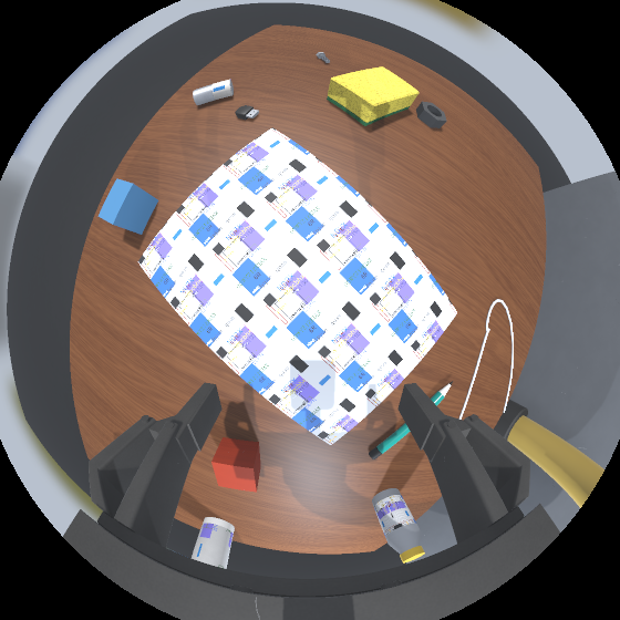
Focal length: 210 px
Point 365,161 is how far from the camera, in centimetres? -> 17.8cm
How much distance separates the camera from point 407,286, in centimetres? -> 19.2cm
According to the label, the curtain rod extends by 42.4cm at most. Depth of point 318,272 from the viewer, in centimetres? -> 18.5cm
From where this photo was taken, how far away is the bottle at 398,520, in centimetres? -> 15.5cm
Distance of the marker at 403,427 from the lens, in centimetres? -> 19.8cm
